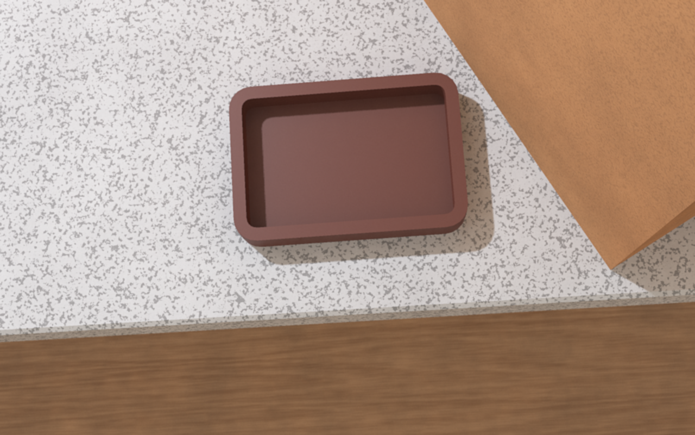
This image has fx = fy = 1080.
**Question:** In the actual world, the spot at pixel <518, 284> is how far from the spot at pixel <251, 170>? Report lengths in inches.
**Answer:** About 4.7in

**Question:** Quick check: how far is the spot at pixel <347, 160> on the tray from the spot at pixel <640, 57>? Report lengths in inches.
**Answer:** About 7in

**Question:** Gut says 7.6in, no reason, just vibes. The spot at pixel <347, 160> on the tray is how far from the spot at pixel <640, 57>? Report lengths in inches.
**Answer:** About 7in

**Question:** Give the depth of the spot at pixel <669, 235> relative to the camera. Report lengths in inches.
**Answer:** About 17.2in

